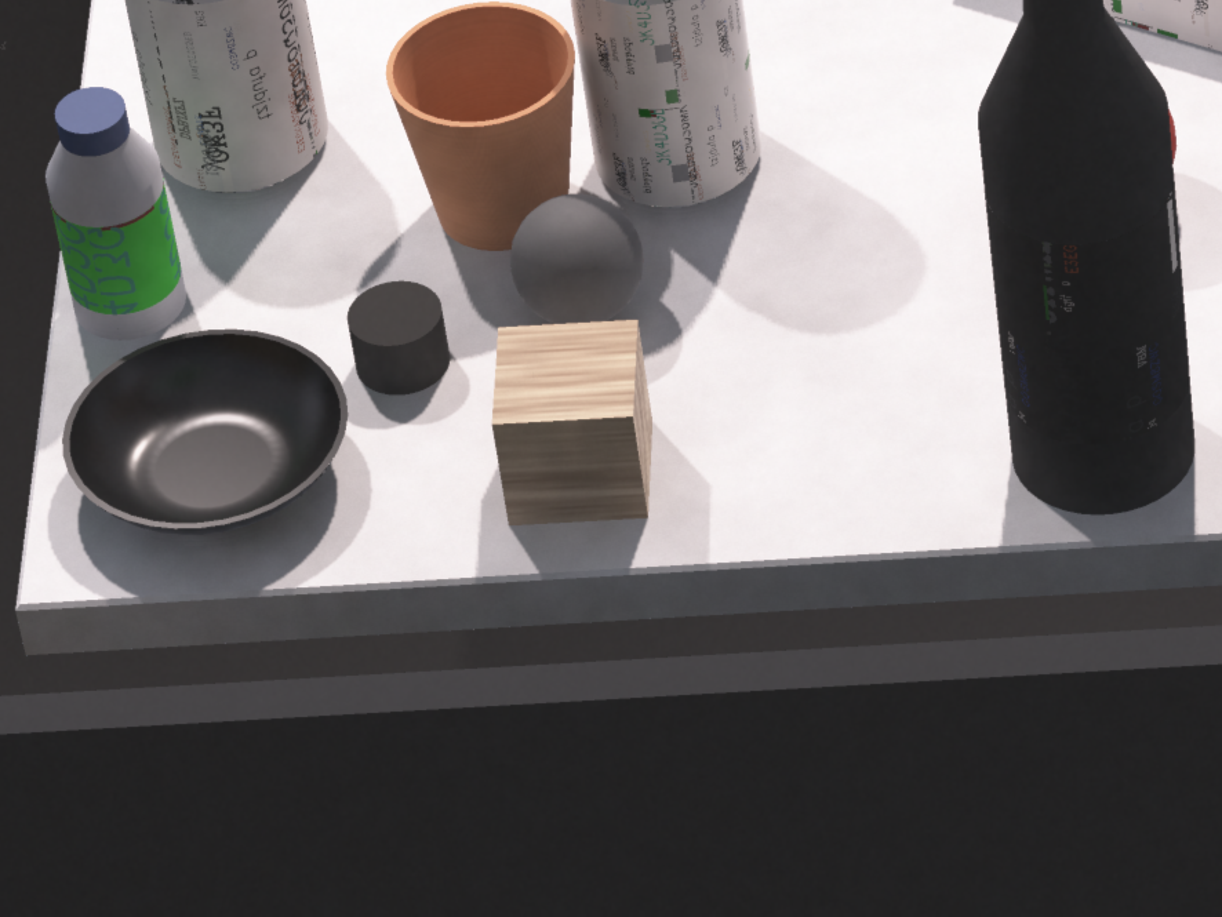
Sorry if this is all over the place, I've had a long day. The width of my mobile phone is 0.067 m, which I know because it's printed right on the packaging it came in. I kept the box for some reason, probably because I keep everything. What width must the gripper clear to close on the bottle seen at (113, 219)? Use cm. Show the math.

Distance ≈ 313.2 cm
Opposite edges: (55, 225), (167, 201)
Span in the image = √((167 - 55)² + (225 - 201)²) = 115 px
Focal length ≈ 7390 px
Actual span = distance × span in the image / focal length = 313.2 × 115 / 7390 = 4.9 cm
